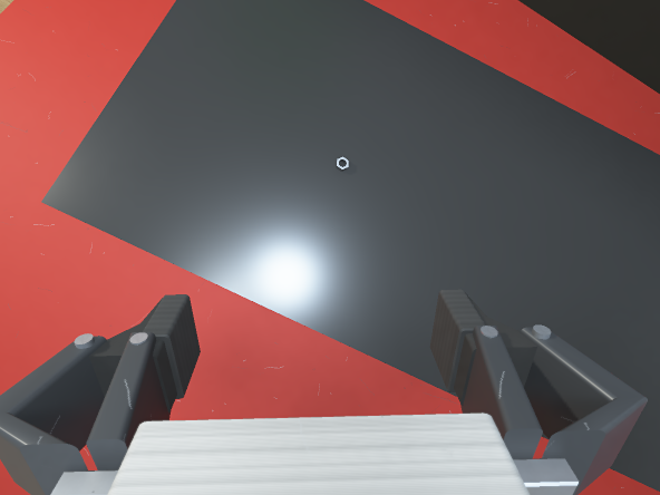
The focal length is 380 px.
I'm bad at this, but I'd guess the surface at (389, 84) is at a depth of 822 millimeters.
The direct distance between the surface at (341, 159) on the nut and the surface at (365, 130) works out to 36 millimeters.
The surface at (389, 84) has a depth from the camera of 337 millimeters.
